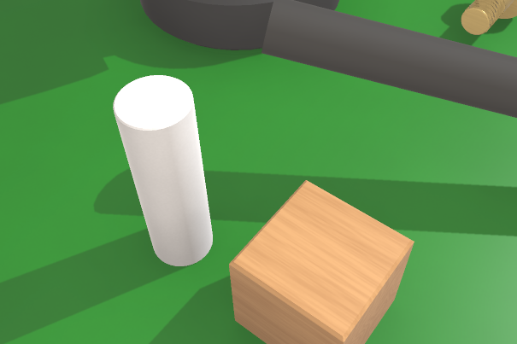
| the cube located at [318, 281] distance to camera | 17.5cm |
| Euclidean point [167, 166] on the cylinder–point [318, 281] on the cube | 5.8cm |
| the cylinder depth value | 18cm |
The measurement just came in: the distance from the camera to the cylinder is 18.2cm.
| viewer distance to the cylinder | 18.2cm |
